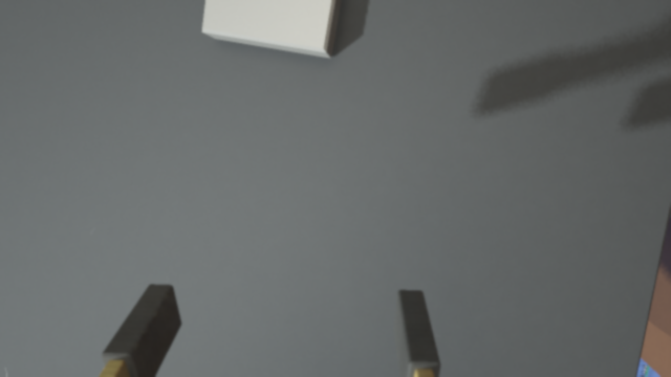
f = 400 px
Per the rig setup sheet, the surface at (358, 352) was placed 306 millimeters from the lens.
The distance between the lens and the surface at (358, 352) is 306 millimeters.
